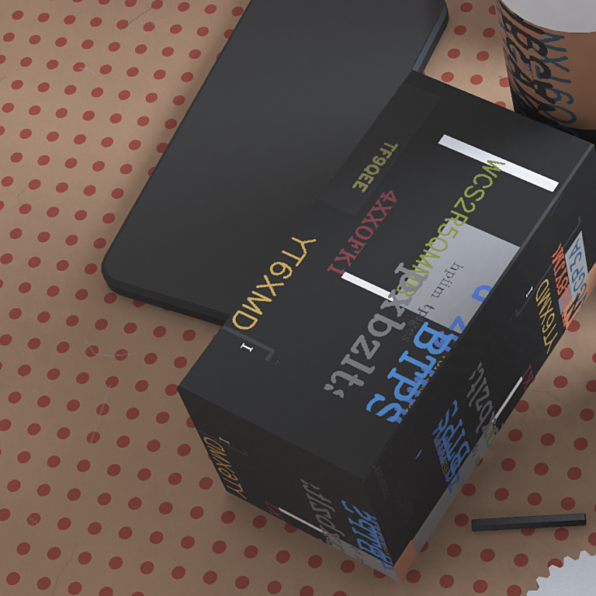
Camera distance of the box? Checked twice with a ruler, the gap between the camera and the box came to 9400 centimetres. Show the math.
9400 centimetres can't be right, so I'll go by the picture.
Actual span ≈ 15.5 cm
Opposite edges: (269, 513), (530, 118)
Span in pixels = √((530 - 269)² + (513 - 118)²) = 473 px
Focal length ≈ 2190 px
Distance from the camera = focal length × actual span / span in pixels = 2190 × 15.5 / 473 = 71.8 cm
